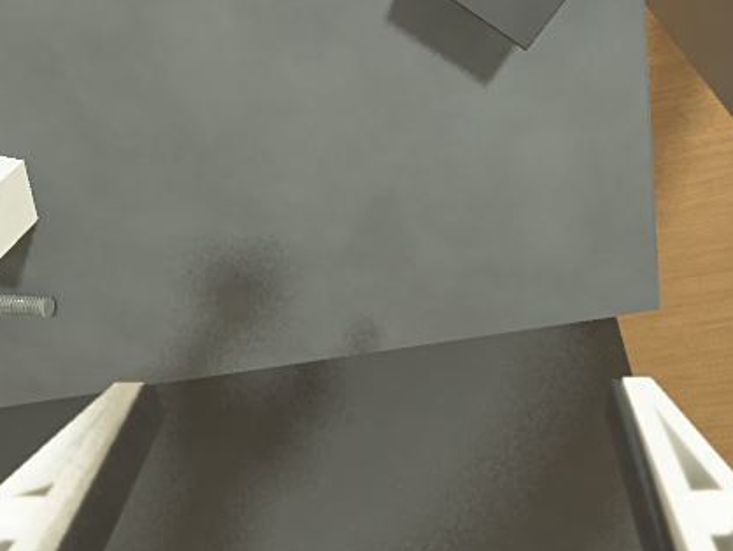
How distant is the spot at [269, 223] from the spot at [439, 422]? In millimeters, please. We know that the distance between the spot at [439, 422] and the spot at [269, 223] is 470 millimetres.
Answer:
470 millimetres.
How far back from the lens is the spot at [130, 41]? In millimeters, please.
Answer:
Roughly 275 millimetres.
